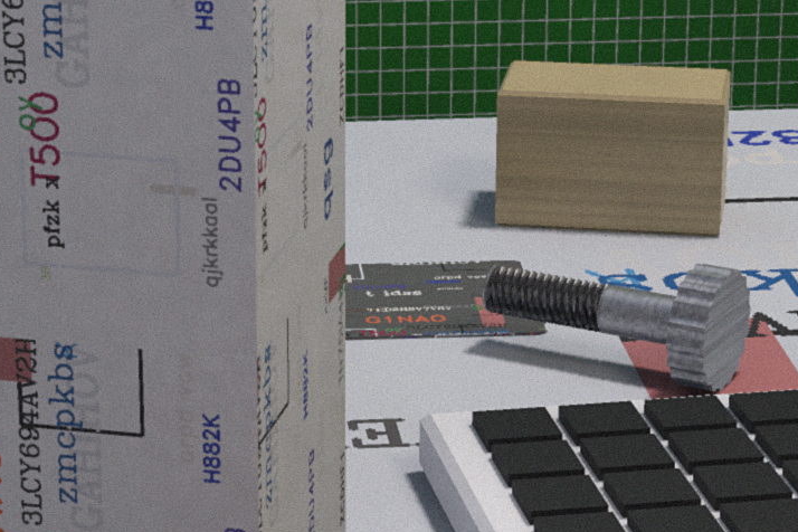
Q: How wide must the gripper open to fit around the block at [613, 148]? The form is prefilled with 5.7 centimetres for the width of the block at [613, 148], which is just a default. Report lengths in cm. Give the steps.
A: Distance: about 82.2 cm
Opposite edges: (496, 143), (726, 153)
Apparent span = sqrt((726 - 496)^2 + (153 - 143)^2) = 230 px
Focal length: about 3100 px
Real span = distance * apparent span / focal length = 82.2 * 230 / 3100 = 6.1 cm
